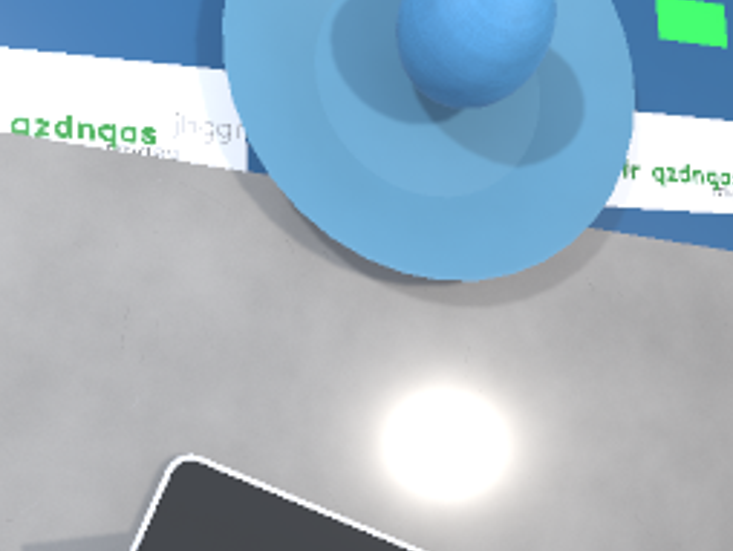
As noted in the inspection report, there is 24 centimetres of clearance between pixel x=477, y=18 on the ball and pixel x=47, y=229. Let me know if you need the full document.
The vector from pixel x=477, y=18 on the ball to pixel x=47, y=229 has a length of 24 centimetres.
